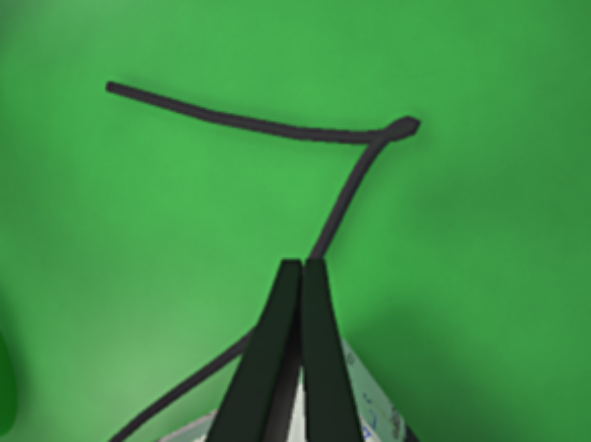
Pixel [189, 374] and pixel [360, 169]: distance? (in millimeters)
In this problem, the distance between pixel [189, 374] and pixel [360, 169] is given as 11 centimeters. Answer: 110 millimetres
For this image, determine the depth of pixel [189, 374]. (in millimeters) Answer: approx. 183 millimetres
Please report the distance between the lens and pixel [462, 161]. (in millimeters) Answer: approx. 153 millimetres
